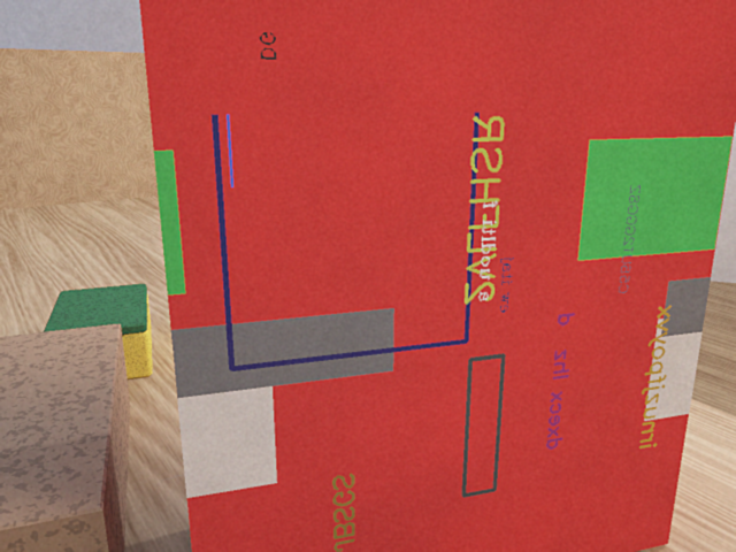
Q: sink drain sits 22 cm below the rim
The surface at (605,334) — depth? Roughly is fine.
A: ~20 cm.
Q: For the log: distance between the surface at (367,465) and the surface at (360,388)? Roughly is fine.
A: ~3 cm.
